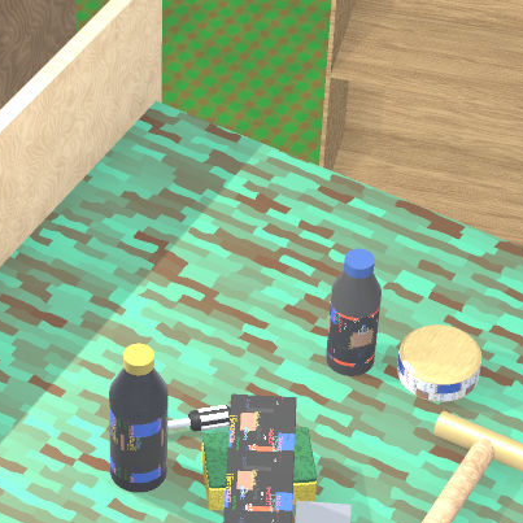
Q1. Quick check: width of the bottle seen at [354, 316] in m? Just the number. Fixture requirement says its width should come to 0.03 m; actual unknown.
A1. 0.05

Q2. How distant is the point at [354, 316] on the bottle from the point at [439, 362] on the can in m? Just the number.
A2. 0.11

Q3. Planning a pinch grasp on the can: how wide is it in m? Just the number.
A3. 0.08

